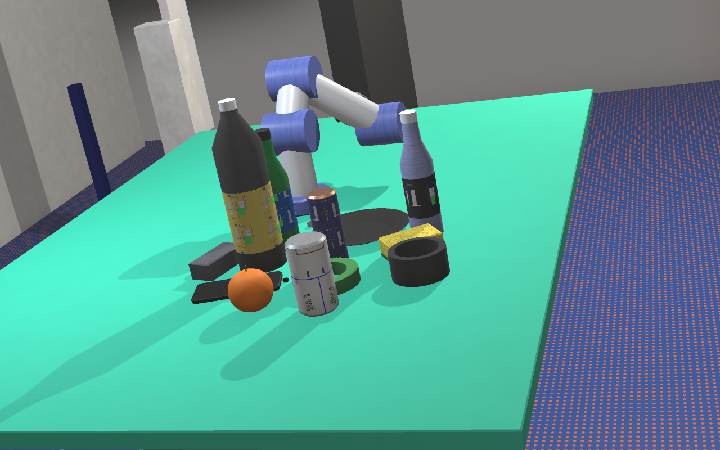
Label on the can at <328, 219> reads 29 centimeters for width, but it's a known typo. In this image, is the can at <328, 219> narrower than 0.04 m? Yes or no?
No.
